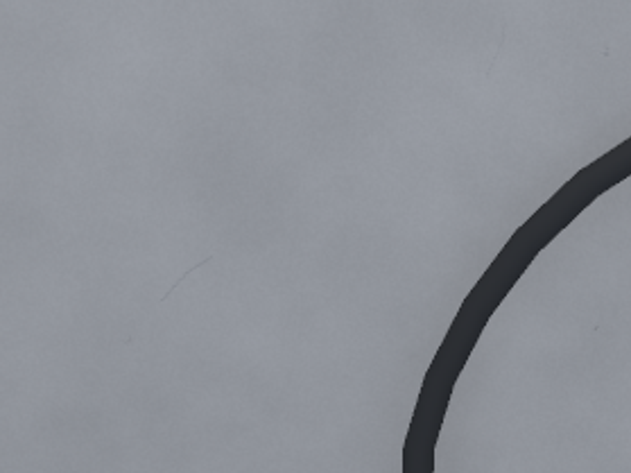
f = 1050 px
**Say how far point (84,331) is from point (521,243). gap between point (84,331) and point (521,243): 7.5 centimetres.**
7.5 centimetres

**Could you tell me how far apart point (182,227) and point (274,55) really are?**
3.3 centimetres

